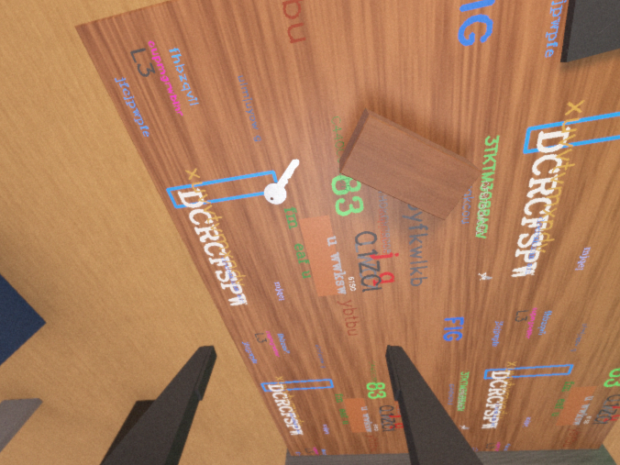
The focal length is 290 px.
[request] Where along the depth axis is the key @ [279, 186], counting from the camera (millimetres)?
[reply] Its depth is about 302 mm.
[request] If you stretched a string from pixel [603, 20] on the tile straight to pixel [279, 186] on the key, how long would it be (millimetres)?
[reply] Roughly 283 mm in a straight line.
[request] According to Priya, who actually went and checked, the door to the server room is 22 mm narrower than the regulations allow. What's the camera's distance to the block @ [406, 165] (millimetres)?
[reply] I'd estimate 246 mm.
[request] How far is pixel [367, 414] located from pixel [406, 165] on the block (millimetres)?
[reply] Approximately 470 mm.
